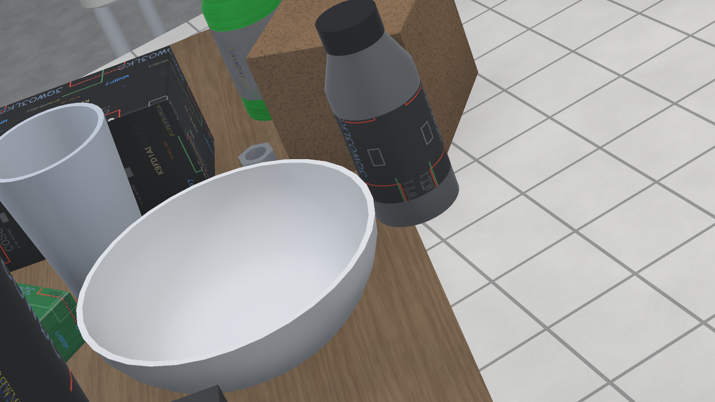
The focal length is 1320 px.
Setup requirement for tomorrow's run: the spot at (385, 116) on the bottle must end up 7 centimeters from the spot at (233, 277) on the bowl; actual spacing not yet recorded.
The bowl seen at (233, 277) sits 65.4 centimeters from the camera.
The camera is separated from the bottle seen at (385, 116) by 61.8 centimeters.
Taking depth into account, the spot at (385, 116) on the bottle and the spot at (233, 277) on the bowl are 11.3 centimeters apart.
